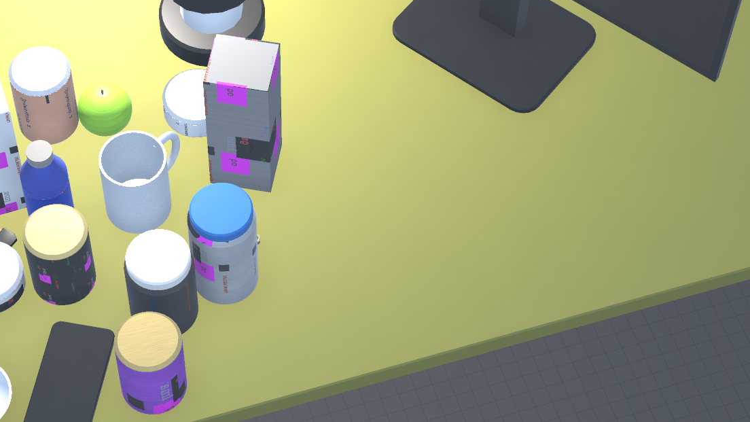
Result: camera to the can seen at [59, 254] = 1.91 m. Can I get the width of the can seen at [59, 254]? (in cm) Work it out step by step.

Distance = 191.0 cm (your figure)
Endpoints: (27, 262), (91, 247)
Apparent size = sqrt((91 - 27)^2 + (262 - 247)^2) = 66 px
Focal length: about 1910 px
True size = distance * apparent size / focal length = 191.0 * 66 / 1910 = 6.6 cm
